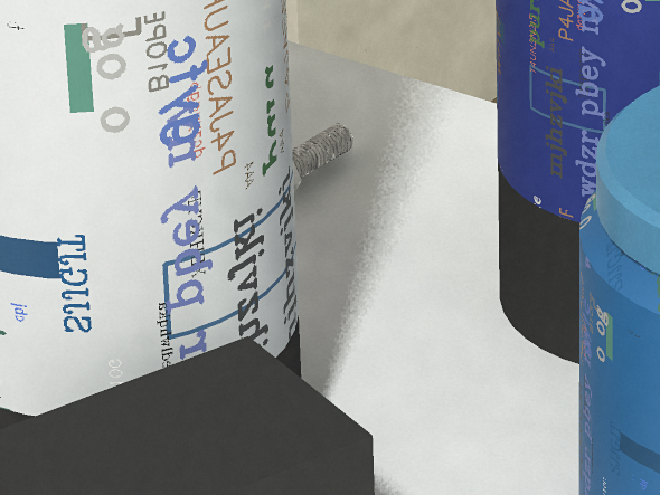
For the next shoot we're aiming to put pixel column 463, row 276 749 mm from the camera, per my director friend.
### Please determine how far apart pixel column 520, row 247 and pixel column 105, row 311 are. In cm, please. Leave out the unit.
13.9

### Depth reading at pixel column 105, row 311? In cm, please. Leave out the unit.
86.1

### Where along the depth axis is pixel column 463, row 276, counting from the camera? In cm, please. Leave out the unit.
100

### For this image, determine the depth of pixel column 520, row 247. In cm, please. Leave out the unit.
96.3

